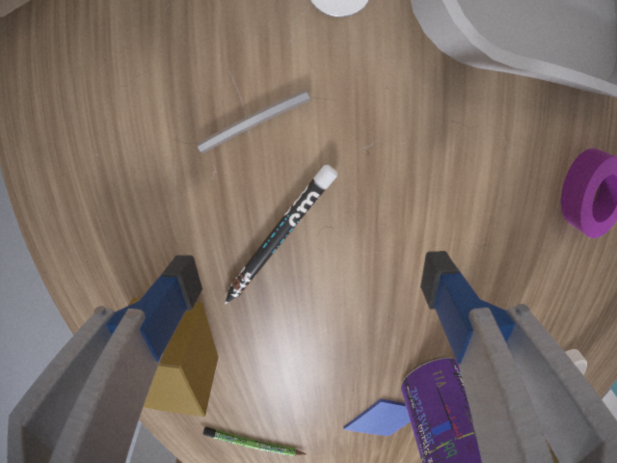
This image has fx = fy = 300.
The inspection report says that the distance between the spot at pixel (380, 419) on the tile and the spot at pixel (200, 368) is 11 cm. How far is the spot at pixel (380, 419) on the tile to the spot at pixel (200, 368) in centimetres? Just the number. 11
